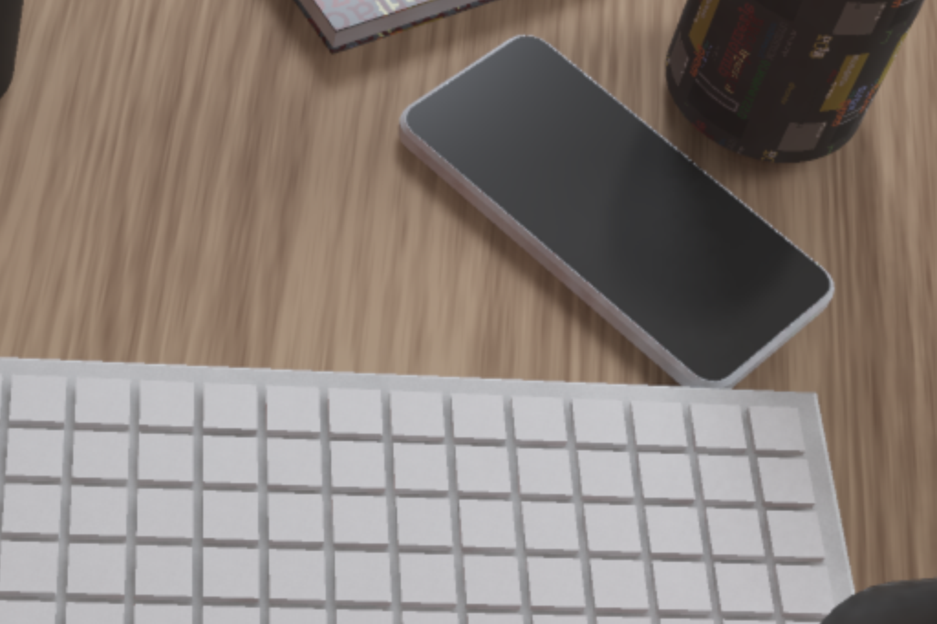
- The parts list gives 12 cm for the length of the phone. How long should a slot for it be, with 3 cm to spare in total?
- 15 cm
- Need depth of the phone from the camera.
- 52.6 cm
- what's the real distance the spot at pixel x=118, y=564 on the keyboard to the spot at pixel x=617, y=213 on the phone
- 17.8 cm
